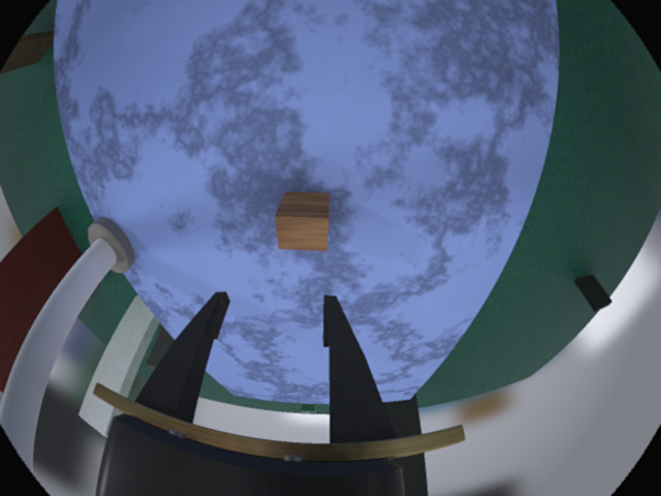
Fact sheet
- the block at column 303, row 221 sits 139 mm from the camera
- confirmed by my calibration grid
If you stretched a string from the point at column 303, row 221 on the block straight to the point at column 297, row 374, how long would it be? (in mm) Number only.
341
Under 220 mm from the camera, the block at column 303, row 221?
Yes.
